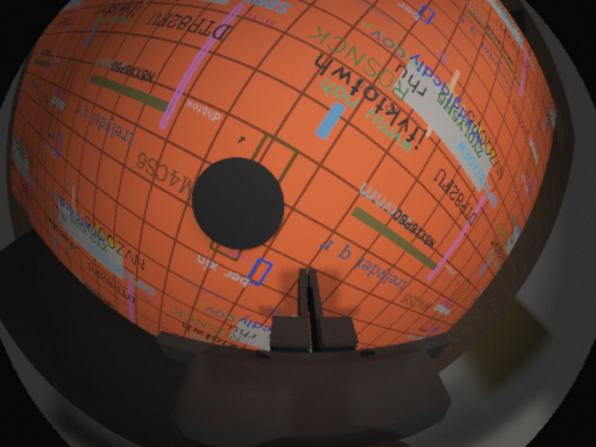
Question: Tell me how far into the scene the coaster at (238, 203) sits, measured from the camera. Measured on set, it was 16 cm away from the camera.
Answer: 16 cm

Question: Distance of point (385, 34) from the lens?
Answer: 10.9 cm

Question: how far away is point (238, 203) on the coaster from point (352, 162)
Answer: 10.1 cm

